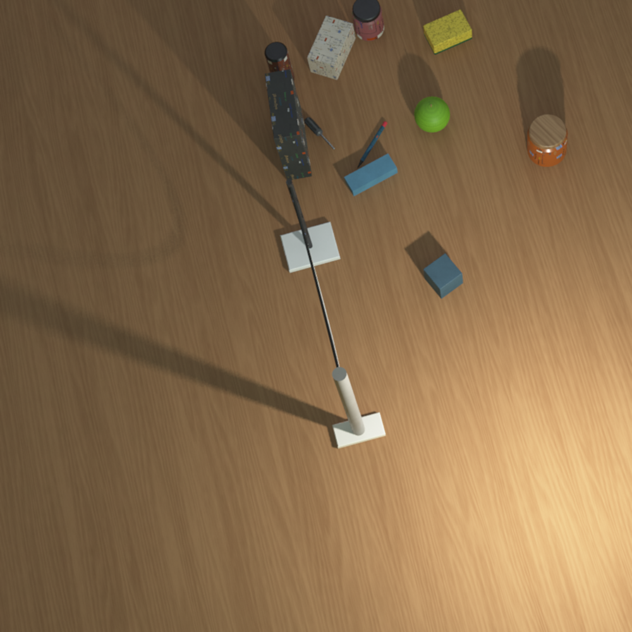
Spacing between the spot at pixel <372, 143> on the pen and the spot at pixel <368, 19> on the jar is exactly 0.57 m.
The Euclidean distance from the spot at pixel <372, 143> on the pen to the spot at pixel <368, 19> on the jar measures 0.57 m.
